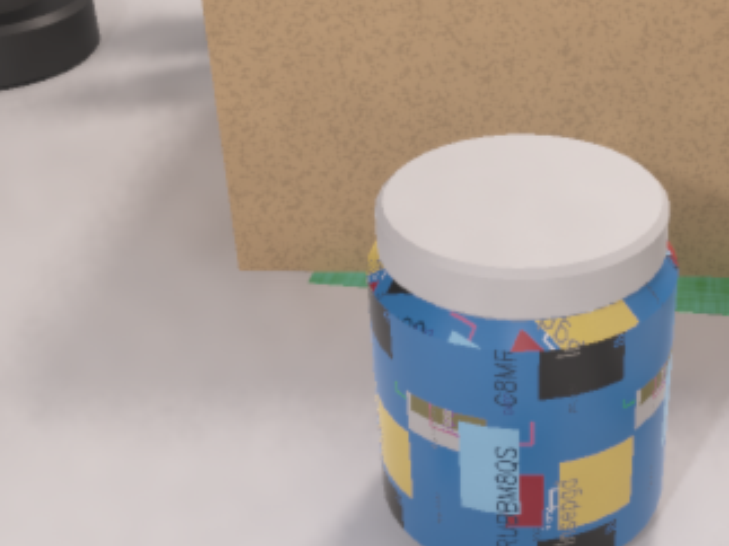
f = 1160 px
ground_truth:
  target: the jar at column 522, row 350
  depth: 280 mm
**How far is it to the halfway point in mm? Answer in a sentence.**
Going by the figure you gave, it's 140 mm.

